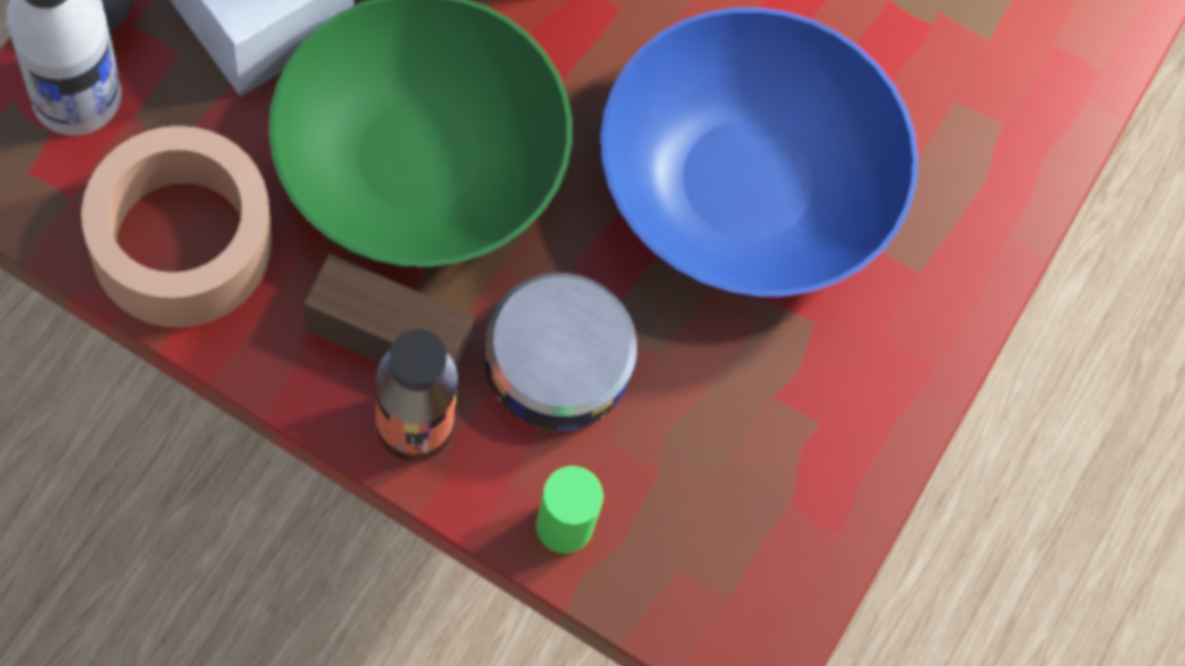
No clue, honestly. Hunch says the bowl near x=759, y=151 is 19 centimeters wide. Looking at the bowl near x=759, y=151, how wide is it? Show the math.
Distance ≈ 131.0 cm
Edges: (602, 151), (917, 151)
Apparent span = 917 - 602 = 315 px
Focal length ≈ 2250 px
True span = distance * apparent span / focal length = 131.0 * 315 / 2250 = 18.3 cm
